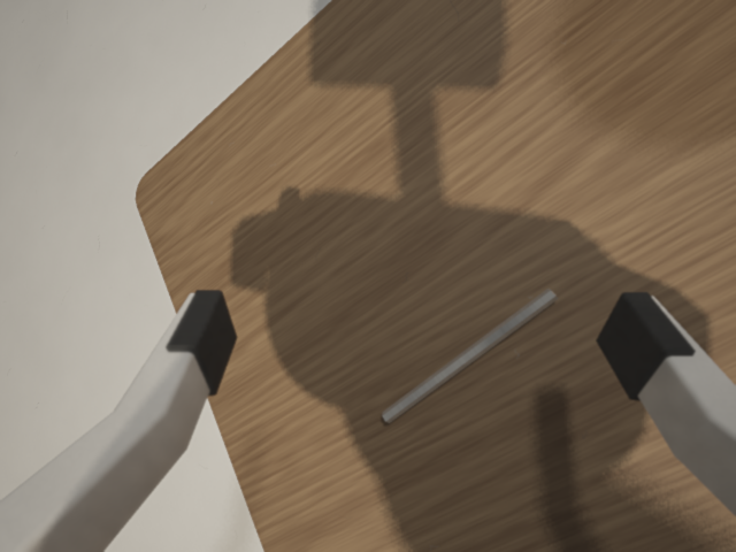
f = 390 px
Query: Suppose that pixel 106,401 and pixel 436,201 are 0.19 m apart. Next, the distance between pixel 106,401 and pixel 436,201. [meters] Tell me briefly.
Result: 0.19 m
